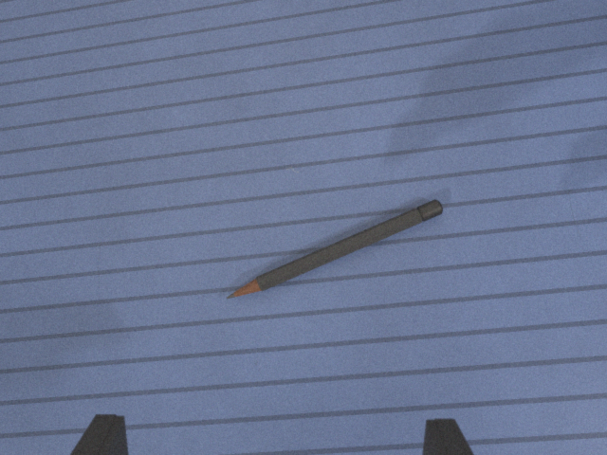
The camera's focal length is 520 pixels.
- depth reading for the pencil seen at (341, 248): 23 cm
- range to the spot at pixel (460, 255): 23 cm
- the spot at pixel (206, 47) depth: 28 cm
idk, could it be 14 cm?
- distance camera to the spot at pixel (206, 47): 28 cm
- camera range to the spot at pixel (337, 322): 23 cm
